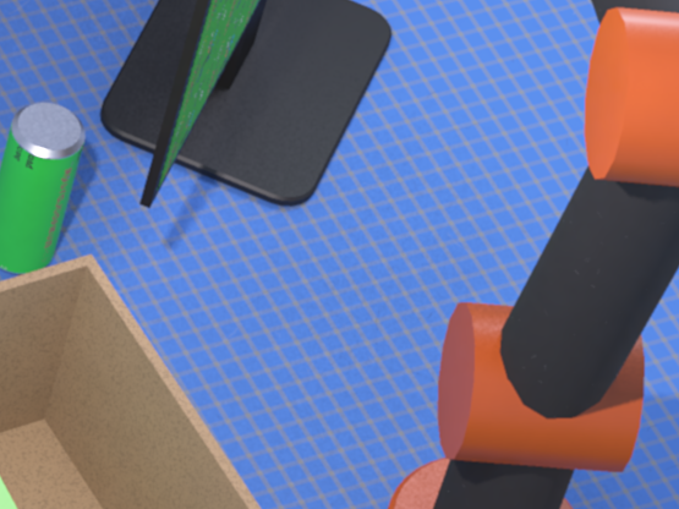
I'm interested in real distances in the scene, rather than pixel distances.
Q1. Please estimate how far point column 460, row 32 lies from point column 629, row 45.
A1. That's roughly 0.89 m.

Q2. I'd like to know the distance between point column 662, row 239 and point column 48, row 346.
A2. They're about 0.54 m apart.

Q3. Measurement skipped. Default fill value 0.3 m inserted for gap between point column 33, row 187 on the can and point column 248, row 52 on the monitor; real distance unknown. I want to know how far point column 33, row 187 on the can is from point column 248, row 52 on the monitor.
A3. Somewhere around 0.31 m.

